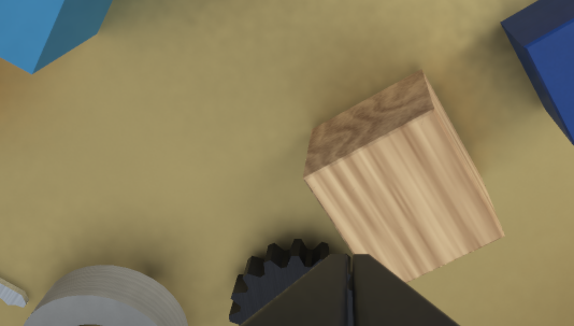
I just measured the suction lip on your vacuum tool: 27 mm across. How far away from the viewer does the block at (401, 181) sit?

About 182 mm from the camera.

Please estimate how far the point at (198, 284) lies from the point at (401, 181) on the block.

About 101 mm.

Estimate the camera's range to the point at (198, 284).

249 mm, roughly.

